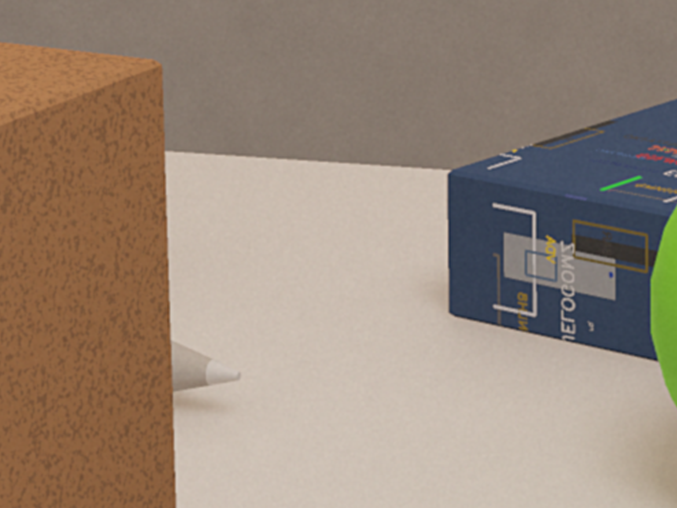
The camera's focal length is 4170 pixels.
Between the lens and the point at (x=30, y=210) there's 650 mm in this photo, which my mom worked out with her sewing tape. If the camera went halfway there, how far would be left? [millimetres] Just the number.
325

